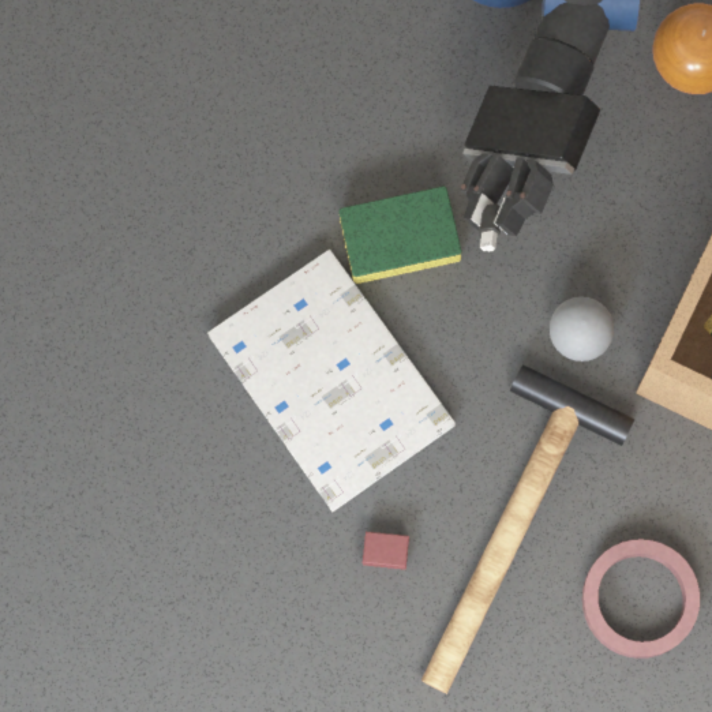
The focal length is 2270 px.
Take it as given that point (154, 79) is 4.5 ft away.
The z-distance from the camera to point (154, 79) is 4.5 ft.
